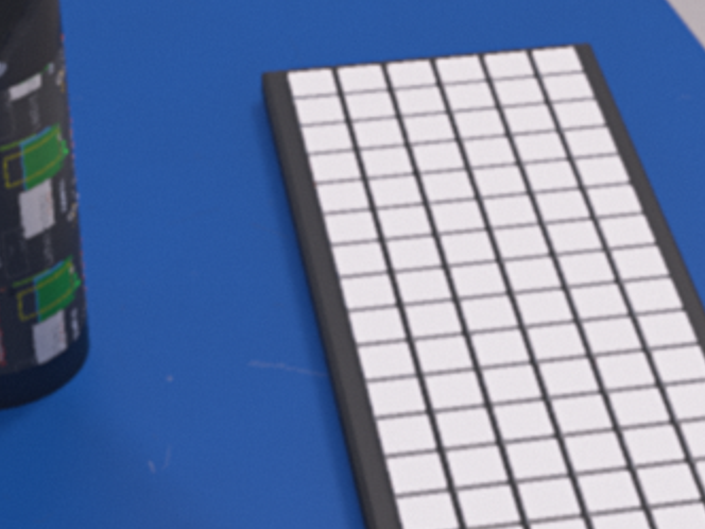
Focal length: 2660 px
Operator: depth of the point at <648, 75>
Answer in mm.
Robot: 1046 mm
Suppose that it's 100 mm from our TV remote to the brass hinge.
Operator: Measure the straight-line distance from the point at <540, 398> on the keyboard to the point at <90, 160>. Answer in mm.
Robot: 228 mm
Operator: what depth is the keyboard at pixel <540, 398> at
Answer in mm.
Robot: 861 mm
